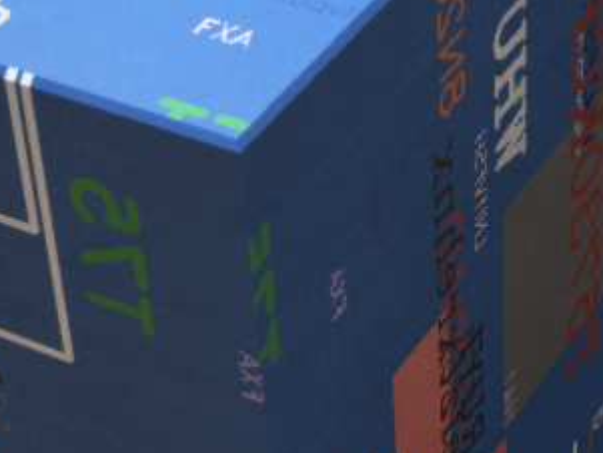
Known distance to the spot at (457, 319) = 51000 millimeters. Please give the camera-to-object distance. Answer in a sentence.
It looks closer to 252 millimeters, so I'd double-check that 51000 millimeters.
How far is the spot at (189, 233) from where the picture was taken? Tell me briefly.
Close to 206 millimeters.
